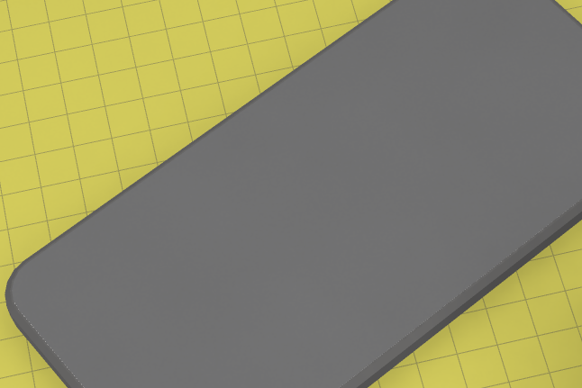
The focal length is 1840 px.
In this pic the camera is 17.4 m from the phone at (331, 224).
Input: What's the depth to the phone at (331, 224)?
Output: I think there's been a mix-up: it looks like 17.4 inches, not 17.4 m.
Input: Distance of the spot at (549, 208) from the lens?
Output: 17.4 inches
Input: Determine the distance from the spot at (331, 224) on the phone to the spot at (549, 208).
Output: 2.1 inches
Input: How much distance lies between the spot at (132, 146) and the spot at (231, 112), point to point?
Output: 1 inch
